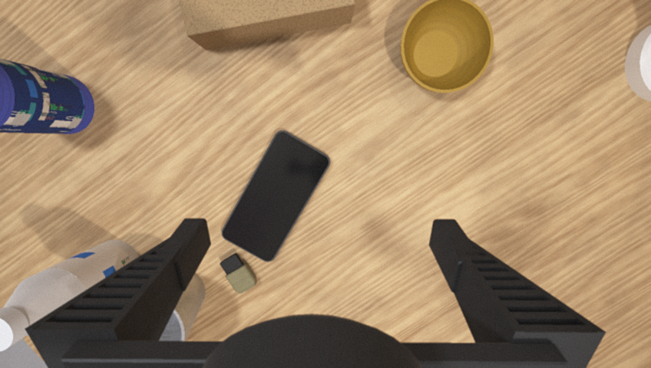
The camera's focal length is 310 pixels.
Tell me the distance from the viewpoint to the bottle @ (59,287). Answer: approx. 277 millimeters
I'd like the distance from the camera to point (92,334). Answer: approx. 80 millimeters
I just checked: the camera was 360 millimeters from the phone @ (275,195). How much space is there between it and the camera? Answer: 360 millimeters
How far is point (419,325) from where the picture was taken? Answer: approx. 392 millimeters
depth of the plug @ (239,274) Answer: approx. 367 millimeters
